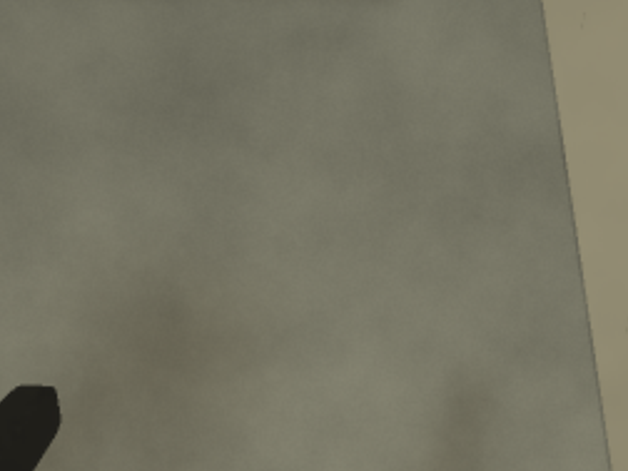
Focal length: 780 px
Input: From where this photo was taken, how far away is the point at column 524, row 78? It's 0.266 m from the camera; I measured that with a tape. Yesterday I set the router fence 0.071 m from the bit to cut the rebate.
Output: 0.266 m
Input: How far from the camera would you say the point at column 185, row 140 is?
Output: Roughly 0.258 m
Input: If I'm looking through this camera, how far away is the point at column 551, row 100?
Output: Roughly 0.266 m
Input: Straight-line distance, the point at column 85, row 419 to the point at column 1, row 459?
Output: Roughly 0.131 m
